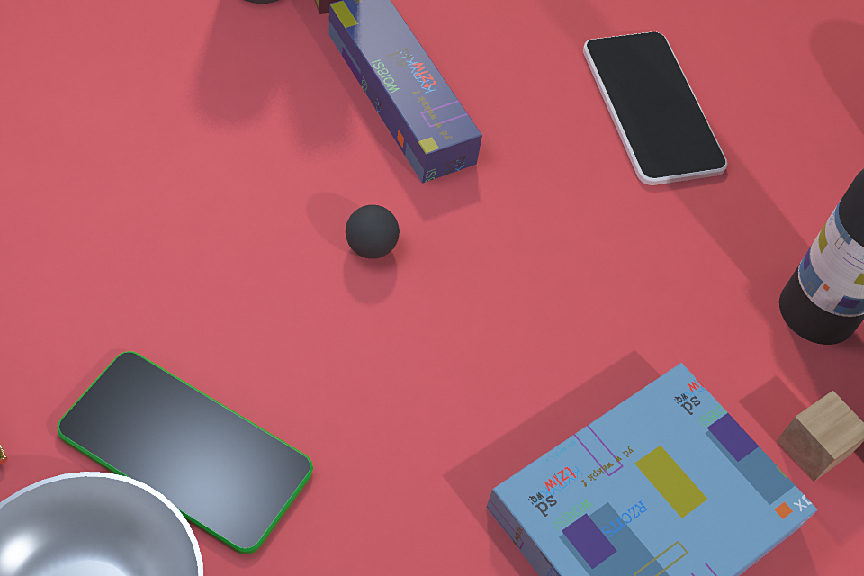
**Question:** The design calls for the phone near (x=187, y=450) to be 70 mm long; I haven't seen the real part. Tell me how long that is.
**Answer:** 159 mm

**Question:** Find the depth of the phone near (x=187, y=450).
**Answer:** 739 mm

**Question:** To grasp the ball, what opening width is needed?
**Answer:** 38 mm

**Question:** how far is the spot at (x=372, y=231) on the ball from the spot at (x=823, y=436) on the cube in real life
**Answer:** 339 mm

